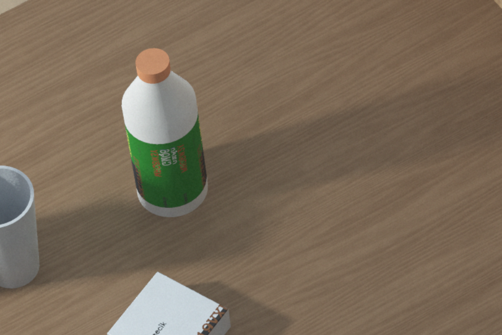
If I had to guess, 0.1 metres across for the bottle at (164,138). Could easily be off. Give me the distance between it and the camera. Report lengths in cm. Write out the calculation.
Real span ≈ 6.6 cm
Opposite edges: (128, 138), (199, 126)
Apparent span = √((199 − 128)² + (138 − 126)²) = 72 px
Focal length ≈ 2370 px
Distance = focal length × real span ÷ apparent span = 2370 × 6.6 ÷ 72 = 217.2 cm
